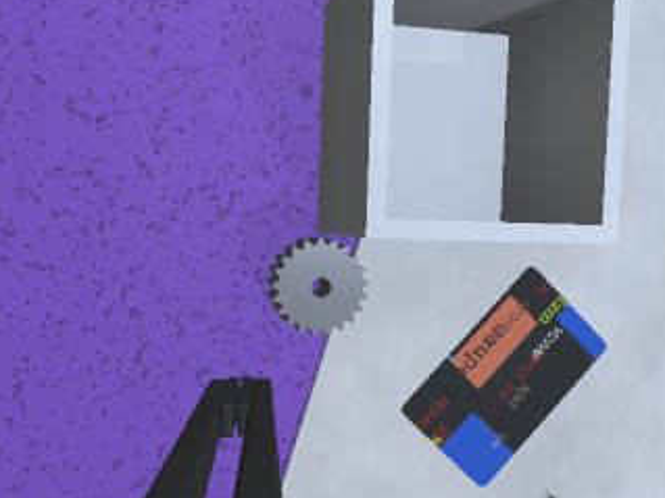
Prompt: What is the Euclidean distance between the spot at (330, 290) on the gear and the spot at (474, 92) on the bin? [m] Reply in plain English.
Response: Just about 0.104 meters.

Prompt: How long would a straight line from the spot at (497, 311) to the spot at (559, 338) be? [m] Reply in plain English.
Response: They're about 0.033 meters apart.

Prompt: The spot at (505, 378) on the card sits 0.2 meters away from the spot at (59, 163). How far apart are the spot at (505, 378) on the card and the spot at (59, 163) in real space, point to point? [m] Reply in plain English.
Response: Straight line: 0.2 meters.

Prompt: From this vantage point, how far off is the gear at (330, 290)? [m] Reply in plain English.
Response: That's 0.247 meters.

